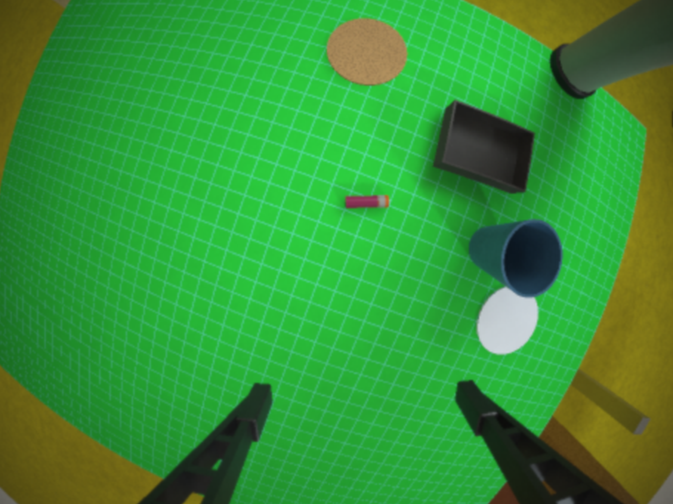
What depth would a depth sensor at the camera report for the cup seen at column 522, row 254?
13.5 inches
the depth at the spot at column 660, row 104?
47.4 inches
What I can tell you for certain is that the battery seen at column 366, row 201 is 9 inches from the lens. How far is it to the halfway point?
4.5 inches
